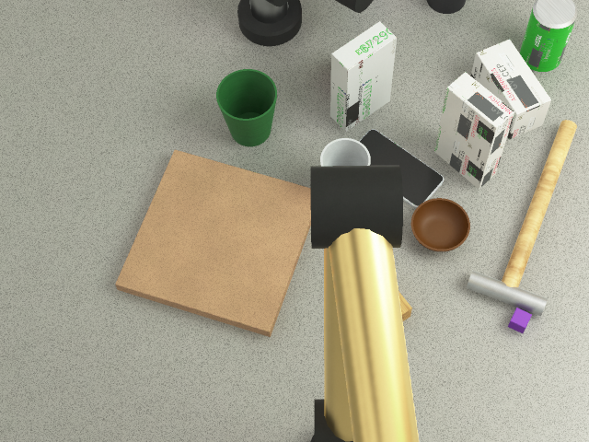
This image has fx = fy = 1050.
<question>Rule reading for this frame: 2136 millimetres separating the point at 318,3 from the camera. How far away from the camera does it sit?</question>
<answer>2136 millimetres</answer>
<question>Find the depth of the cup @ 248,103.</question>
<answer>1998 millimetres</answer>
